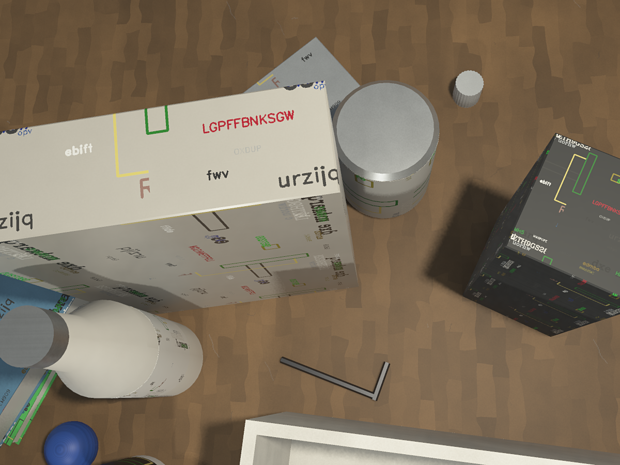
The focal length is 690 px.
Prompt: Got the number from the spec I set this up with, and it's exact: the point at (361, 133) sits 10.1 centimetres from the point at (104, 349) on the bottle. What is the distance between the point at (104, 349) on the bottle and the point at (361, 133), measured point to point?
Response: 10.1 centimetres

